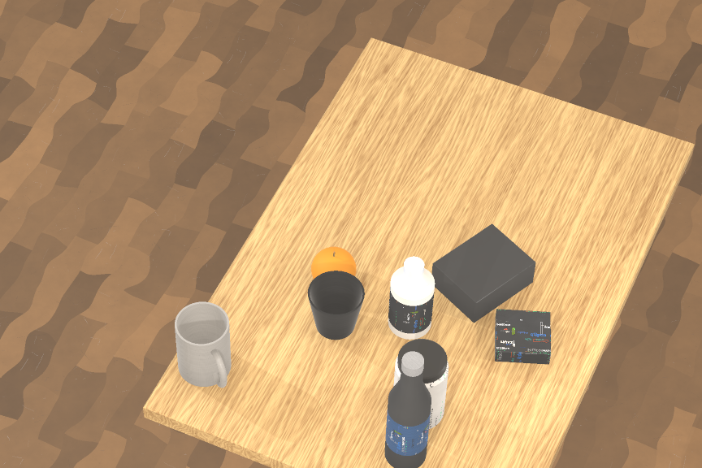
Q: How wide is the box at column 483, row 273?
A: 0.13 m
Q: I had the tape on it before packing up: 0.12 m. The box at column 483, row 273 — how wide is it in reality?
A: 0.12 m
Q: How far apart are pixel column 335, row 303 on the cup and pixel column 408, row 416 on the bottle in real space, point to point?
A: 0.29 m
